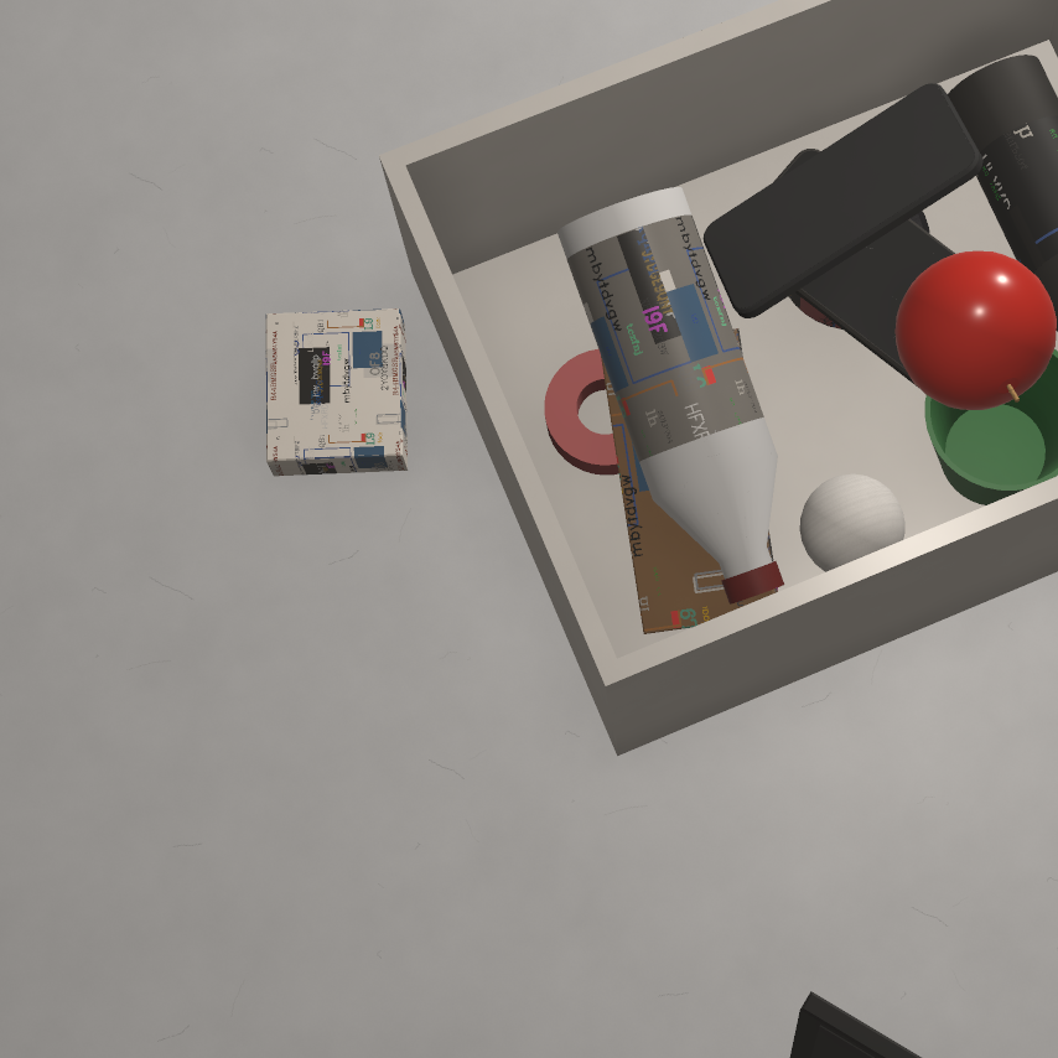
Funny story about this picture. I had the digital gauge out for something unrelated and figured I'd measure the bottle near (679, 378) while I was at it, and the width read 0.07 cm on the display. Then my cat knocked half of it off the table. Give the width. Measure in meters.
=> 0.07 cm can't be right. It looks like about 0.07 m.
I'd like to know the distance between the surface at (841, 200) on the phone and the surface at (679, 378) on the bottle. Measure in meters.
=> My estimate is 0.14 m.
